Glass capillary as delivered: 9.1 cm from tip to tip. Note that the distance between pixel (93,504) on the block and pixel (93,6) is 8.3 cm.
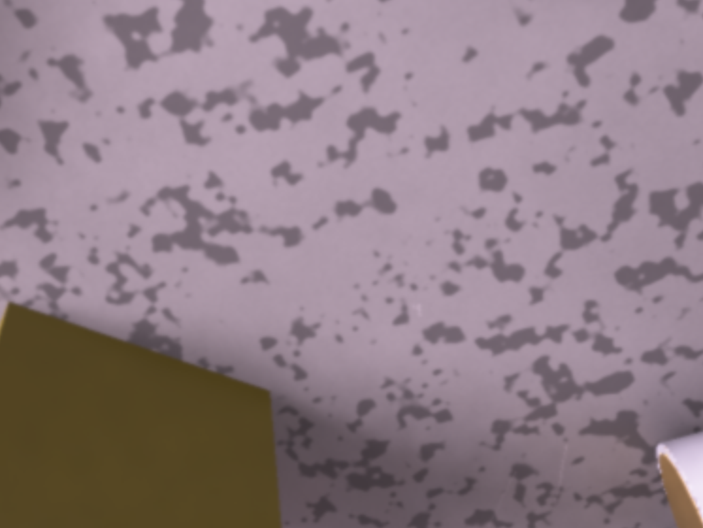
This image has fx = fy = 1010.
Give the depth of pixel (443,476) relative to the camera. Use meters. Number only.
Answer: 0.233
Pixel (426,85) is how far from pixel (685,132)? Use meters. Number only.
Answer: 0.049
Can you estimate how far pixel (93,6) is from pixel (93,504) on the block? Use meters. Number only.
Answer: 0.083
